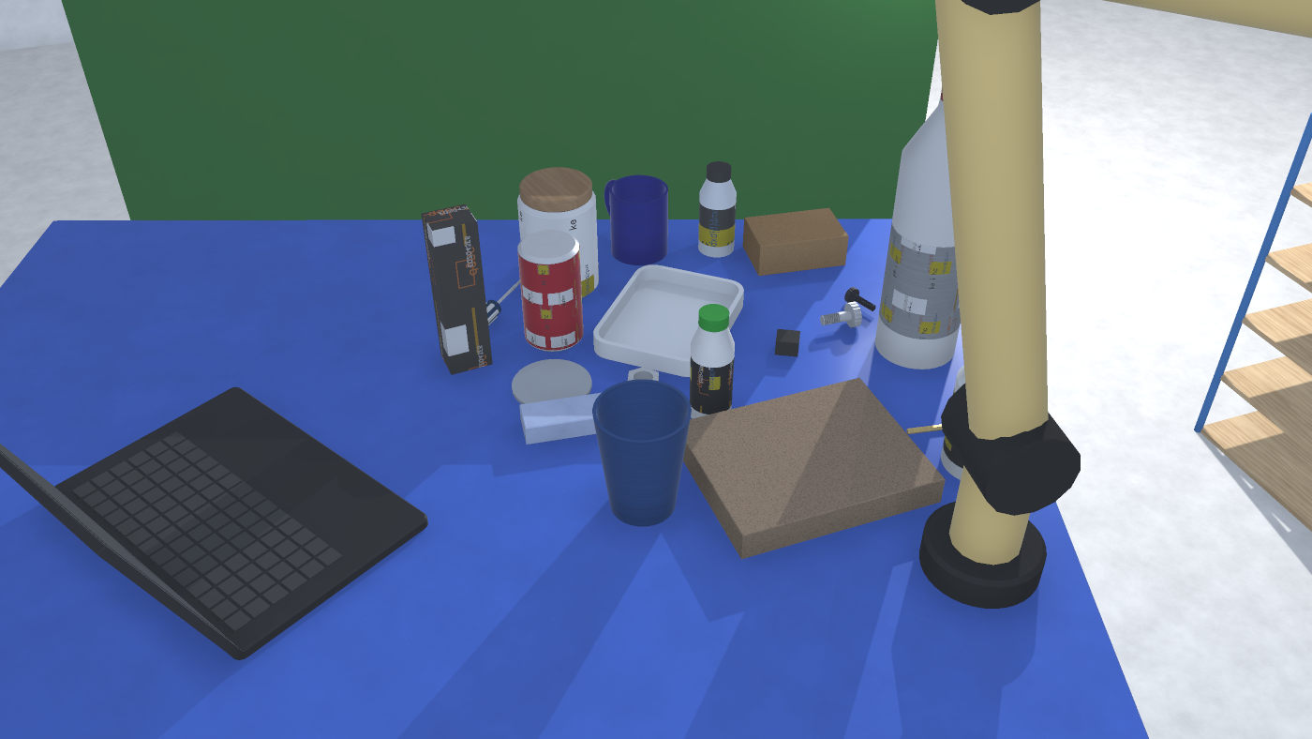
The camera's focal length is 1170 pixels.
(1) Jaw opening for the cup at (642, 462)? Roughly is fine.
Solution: Around 3 in
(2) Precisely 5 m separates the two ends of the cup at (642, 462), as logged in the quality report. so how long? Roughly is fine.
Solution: About 5 in, going by the photo. Is 5 m a typo?
